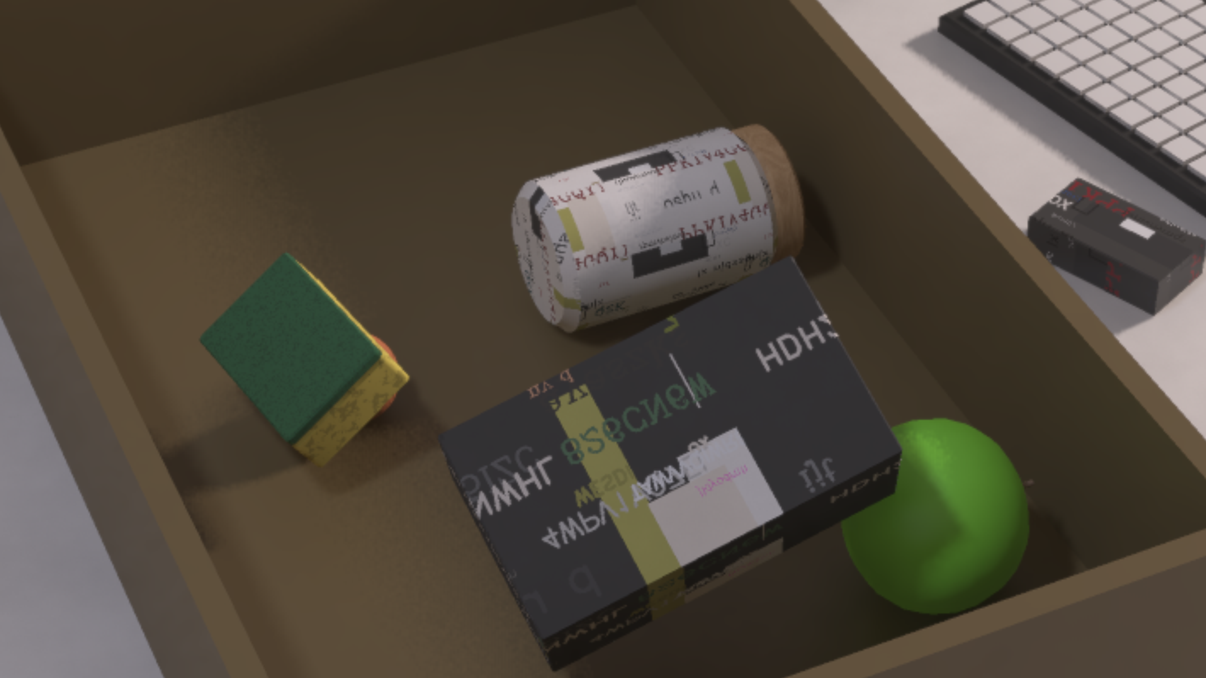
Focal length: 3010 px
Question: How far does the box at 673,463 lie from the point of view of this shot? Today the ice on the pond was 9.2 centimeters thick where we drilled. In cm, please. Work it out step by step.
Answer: True span ≈ 10.6 cm
Edges: (615, 345), (735, 576)
Span in the image = √((735 − 615)² + (576 − 345)²) = 260 px
Distance = focal length × true span ÷ span in the image = 3010 × 10.6 ÷ 260 = 122.7 cm
